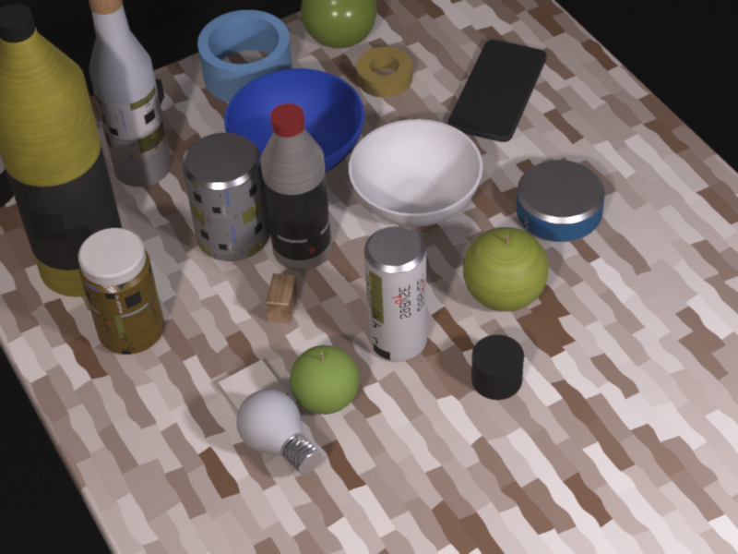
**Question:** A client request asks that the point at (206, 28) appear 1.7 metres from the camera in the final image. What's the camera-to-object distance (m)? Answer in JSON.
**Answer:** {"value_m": 1.59}

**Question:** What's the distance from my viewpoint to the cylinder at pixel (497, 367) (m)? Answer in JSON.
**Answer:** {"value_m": 1.3}

